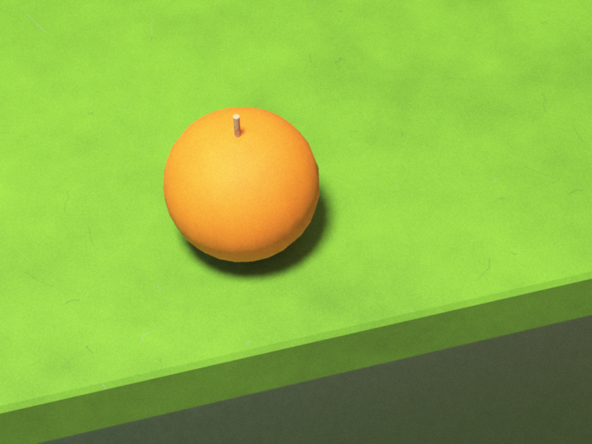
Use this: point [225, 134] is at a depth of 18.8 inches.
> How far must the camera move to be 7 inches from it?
11.8 inches
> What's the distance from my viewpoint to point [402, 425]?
43.8 inches
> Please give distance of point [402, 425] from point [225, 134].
26.4 inches
